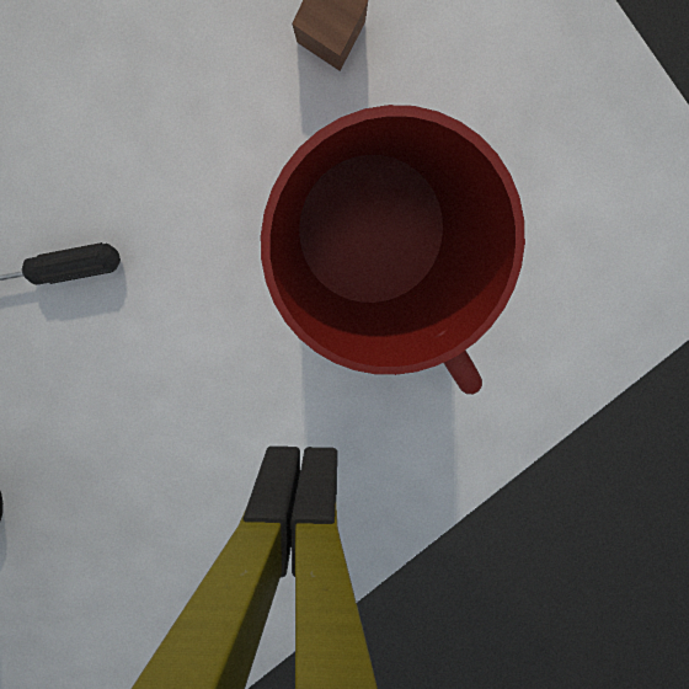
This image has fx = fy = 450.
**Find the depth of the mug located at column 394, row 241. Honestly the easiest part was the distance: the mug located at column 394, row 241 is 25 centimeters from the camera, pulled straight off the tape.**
It's 25 centimeters, as stated.

